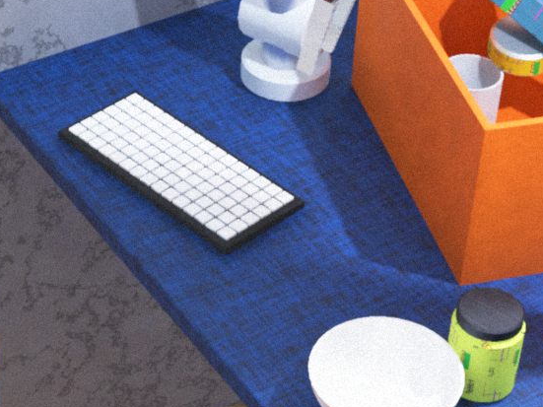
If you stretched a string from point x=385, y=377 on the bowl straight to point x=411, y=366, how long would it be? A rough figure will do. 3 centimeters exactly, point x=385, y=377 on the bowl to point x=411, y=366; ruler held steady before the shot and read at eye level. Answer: 3 centimeters.
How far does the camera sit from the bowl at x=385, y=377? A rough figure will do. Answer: Around 176 centimeters.
